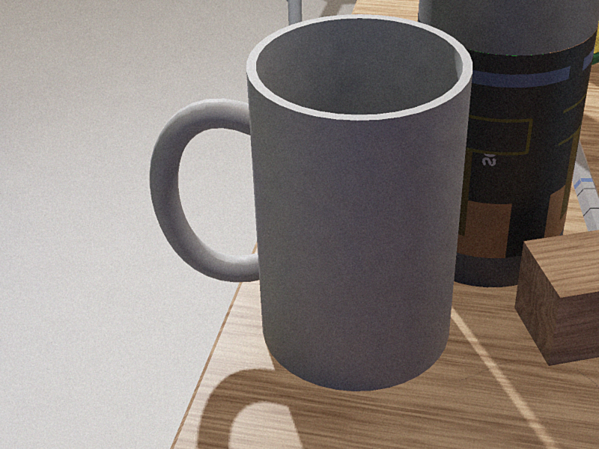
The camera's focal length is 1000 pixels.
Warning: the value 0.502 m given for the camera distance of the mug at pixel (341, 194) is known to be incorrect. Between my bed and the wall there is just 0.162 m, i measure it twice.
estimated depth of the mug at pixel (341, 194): 0.303 m
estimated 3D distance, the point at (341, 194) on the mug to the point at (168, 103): 1.77 m
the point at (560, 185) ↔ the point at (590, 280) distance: 0.046 m
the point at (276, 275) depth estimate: 0.339 m
